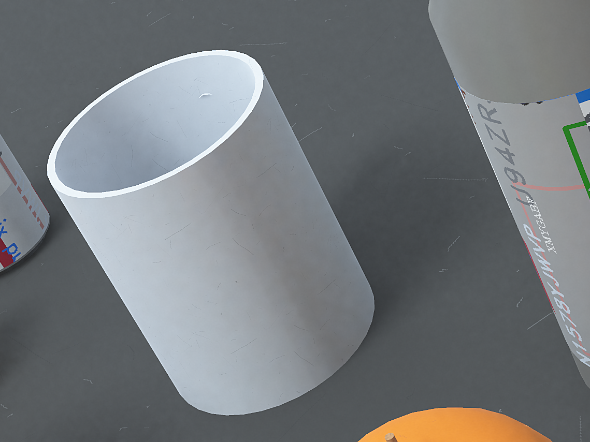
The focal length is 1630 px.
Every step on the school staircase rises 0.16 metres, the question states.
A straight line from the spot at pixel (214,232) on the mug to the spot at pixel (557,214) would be 0.13 metres long.
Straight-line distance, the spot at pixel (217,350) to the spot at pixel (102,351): 0.1 metres.
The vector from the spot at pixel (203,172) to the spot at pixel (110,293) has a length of 0.17 metres.
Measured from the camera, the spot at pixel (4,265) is 0.73 metres away.
